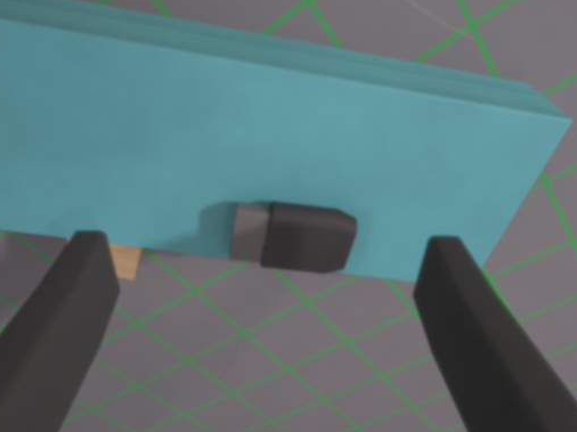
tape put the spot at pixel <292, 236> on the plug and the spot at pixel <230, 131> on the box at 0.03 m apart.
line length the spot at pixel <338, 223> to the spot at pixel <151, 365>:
0.12 m
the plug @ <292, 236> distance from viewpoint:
0.12 m
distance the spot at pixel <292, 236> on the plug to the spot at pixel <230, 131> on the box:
0.03 m
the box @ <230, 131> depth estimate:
0.11 m
